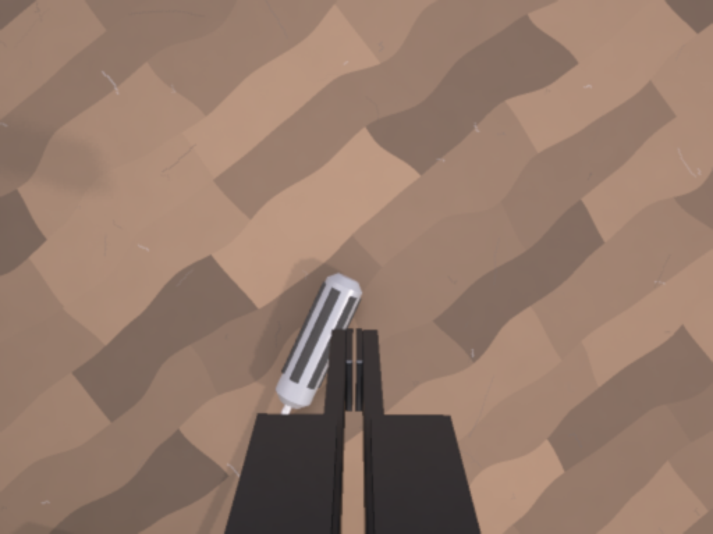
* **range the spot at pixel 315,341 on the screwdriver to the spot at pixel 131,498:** 9.8 cm.
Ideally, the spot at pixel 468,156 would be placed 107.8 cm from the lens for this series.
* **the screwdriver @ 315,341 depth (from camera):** 21.8 cm.
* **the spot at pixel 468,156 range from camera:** 23.1 cm.
